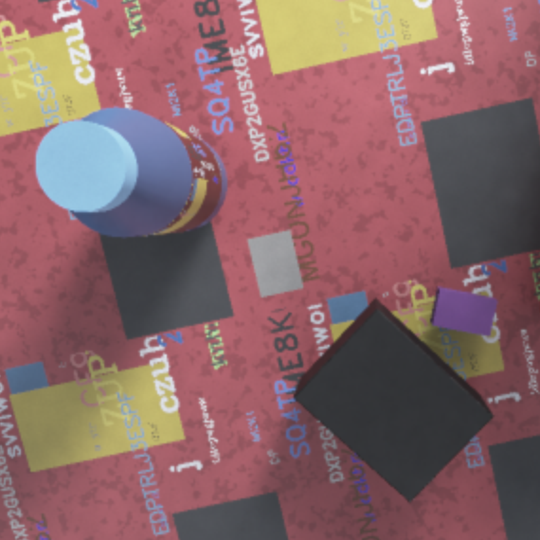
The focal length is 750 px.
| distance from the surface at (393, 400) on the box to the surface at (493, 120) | 5.9 inches |
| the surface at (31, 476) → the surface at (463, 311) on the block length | 9.6 inches |
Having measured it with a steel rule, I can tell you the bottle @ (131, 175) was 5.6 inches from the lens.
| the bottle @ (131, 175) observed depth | 5.6 inches |
